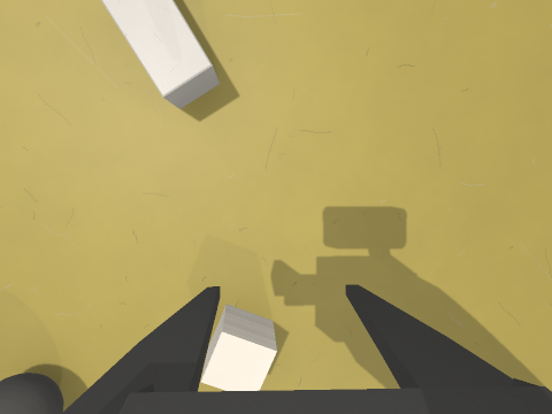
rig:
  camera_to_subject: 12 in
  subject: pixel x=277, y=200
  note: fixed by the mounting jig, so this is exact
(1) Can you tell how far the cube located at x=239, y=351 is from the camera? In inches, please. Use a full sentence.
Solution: Measured from the camera, the cube located at x=239, y=351 is 10.6 in away.
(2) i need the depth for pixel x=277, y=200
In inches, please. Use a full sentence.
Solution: Along the camera's viewing axis, pixel x=277, y=200 is 12 in out.
